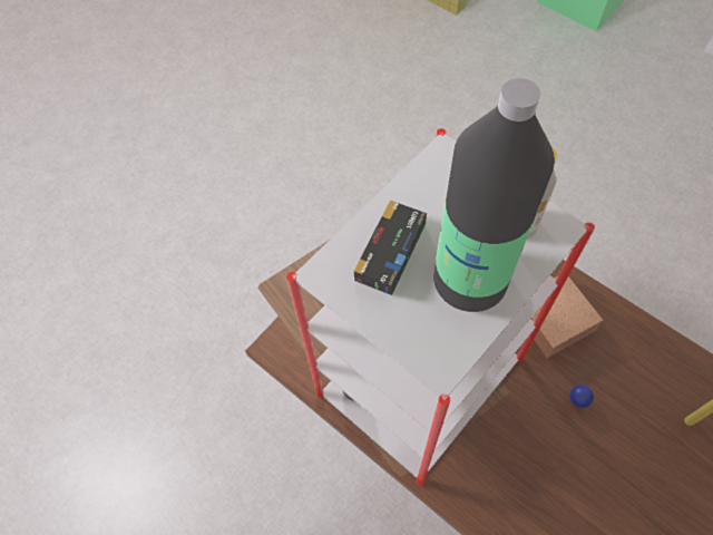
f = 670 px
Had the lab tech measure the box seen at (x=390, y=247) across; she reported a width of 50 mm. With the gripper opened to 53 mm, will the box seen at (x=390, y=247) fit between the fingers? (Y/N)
Y

